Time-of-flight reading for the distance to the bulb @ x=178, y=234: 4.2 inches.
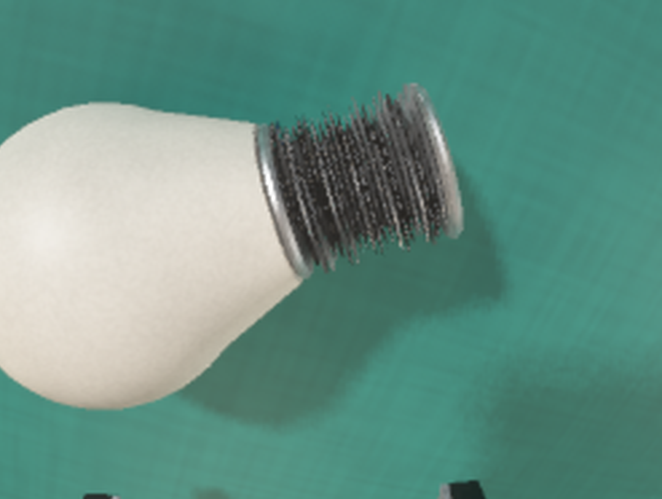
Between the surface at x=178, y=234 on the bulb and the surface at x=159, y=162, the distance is 0.6 inches.
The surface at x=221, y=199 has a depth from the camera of 4.3 inches.
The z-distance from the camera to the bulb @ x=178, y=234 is 4.2 inches.
